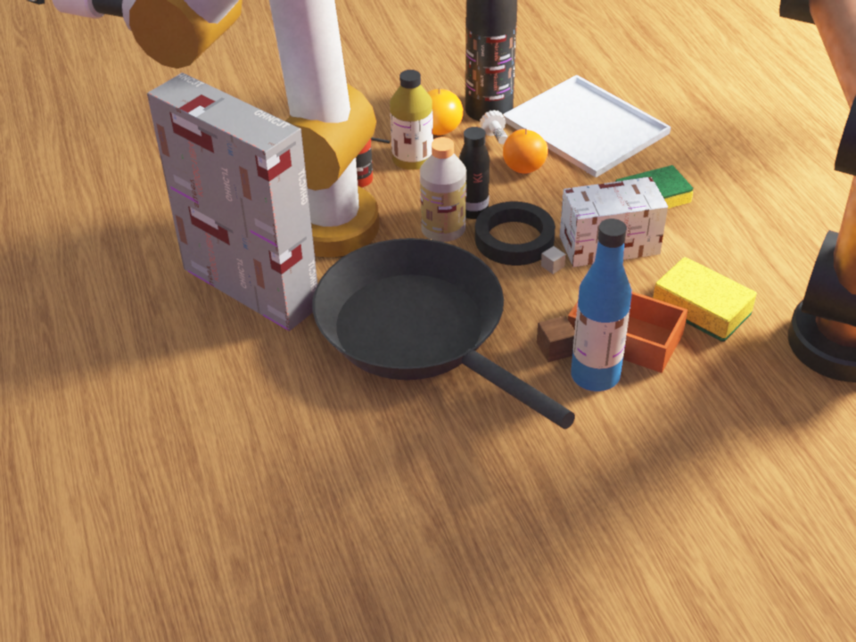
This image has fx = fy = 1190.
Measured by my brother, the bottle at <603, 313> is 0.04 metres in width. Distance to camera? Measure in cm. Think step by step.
True span ≈ 4.0 cm (as stated)
Endpoints: (578, 301), (628, 308)
Span in pixels = √((628 - 578)² + (308 - 301)²) = 50 px
Depth = focal length × true span / span in pixels = 1190 × 4.0 / 50 = 95.2 cm
